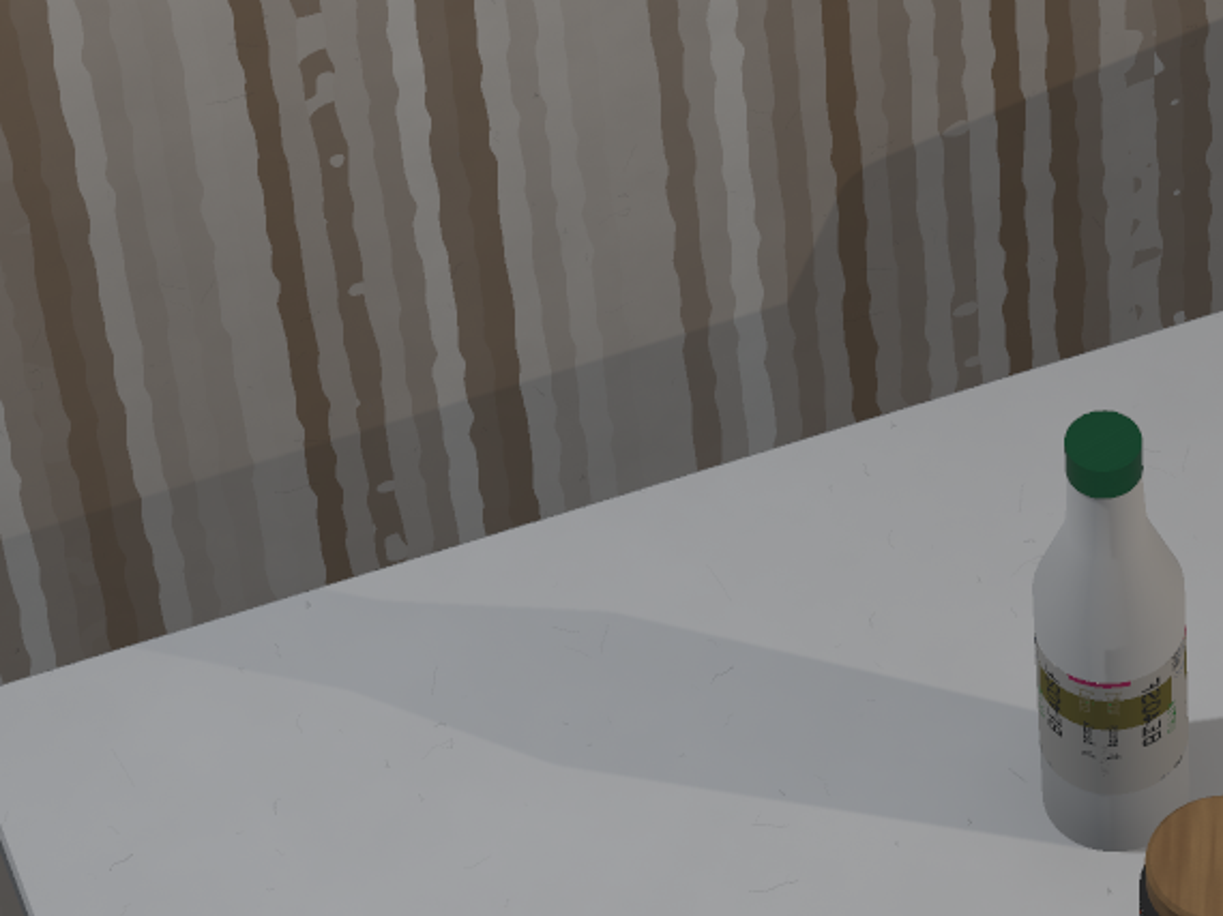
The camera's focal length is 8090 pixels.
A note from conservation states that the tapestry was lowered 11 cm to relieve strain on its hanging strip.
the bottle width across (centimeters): 6
